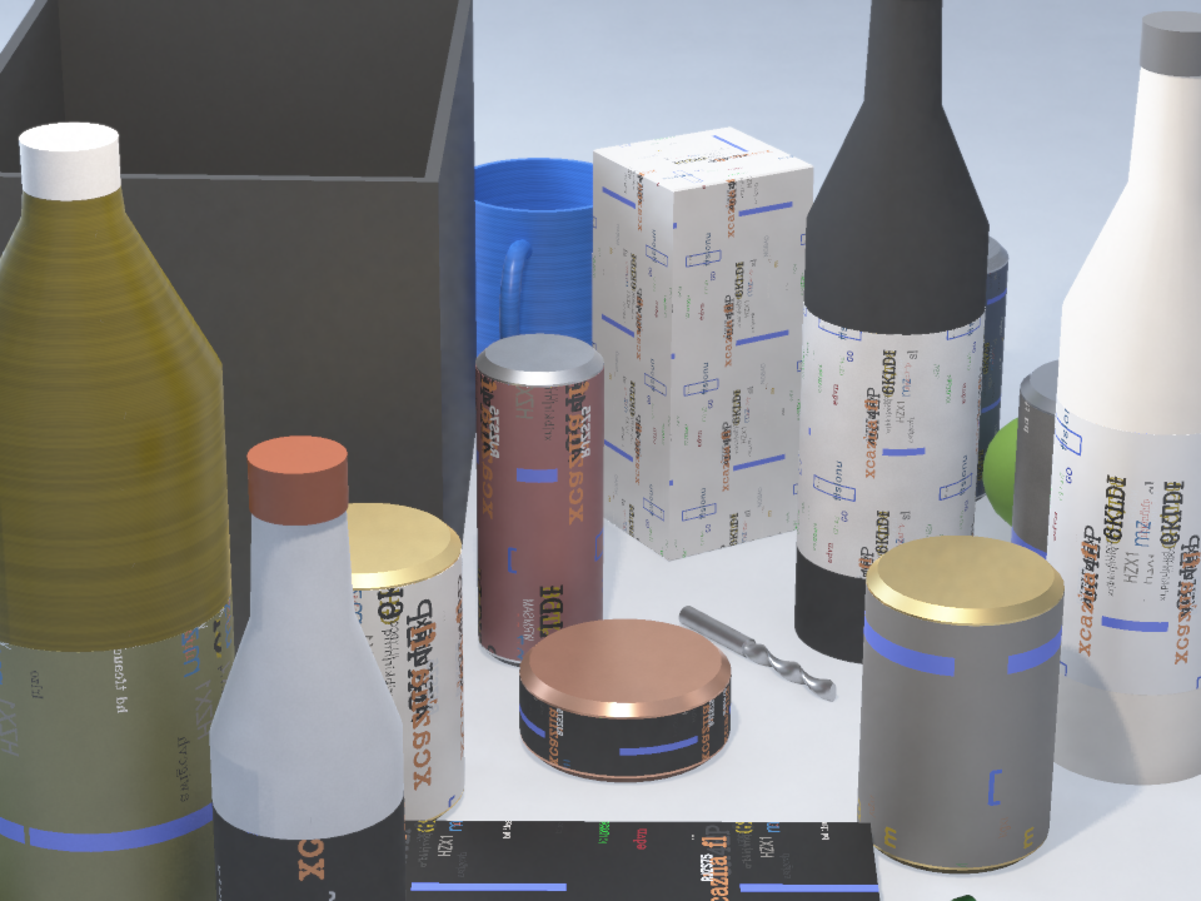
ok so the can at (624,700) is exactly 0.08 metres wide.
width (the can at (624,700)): 0.08 metres
